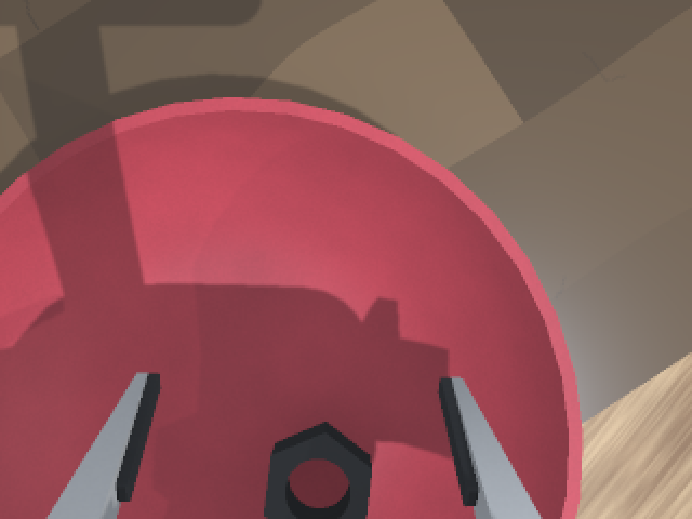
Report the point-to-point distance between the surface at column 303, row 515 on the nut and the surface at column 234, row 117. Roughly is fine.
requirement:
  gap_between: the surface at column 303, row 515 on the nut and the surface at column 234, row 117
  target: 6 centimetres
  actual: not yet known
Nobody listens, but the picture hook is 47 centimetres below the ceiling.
Around 10 centimetres.
